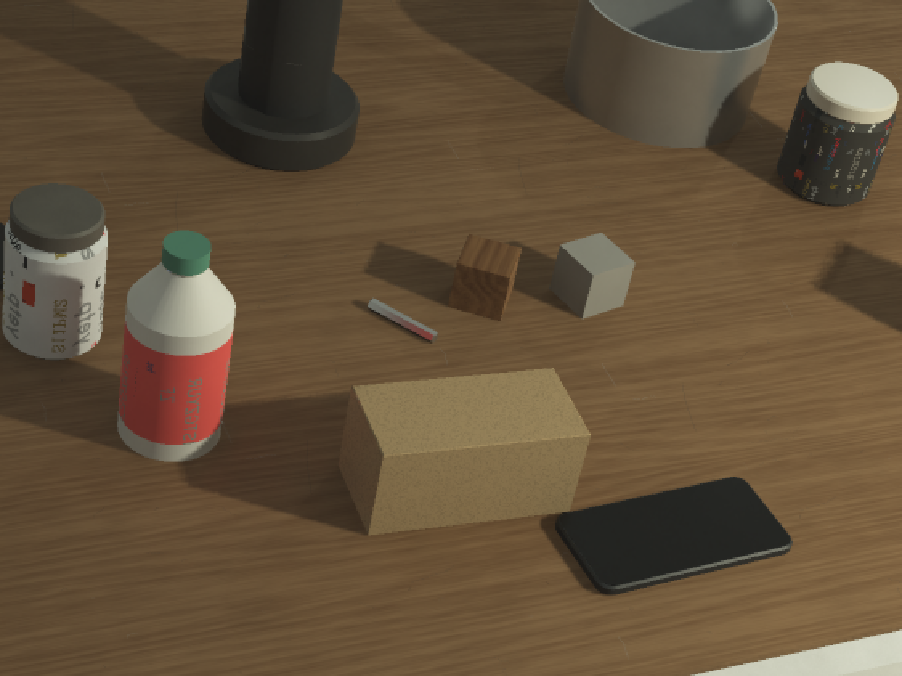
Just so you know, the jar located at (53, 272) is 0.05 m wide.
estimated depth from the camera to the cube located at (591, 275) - 1.14 m
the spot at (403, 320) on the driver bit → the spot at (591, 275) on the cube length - 0.11 m
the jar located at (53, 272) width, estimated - 0.05 m
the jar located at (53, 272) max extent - 0.09 m
